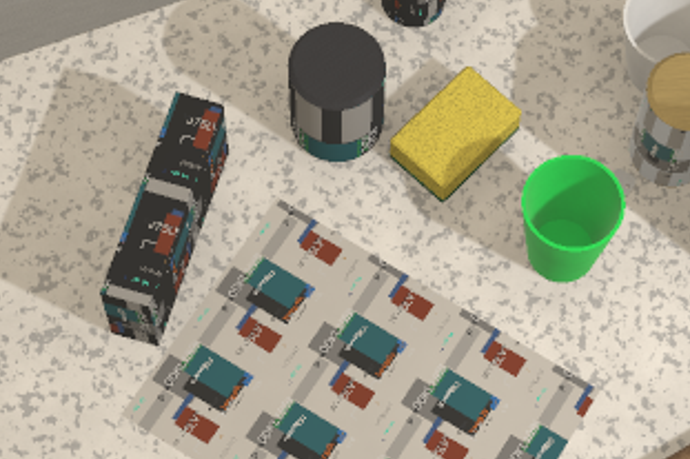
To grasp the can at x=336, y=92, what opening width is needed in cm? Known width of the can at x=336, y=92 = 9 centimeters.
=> 9 centimeters
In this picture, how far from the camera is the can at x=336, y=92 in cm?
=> 219 centimeters from the camera.
